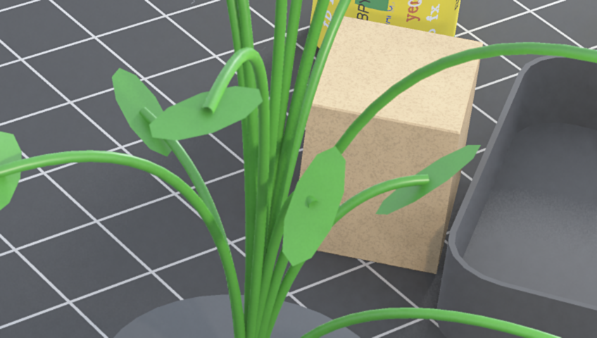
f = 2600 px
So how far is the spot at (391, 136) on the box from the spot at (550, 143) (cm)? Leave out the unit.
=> 16.6
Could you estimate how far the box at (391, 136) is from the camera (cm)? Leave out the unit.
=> 122.5
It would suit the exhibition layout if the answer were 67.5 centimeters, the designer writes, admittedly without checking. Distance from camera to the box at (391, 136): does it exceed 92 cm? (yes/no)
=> yes
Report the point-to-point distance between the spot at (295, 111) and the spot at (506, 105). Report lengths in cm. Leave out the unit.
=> 39.1
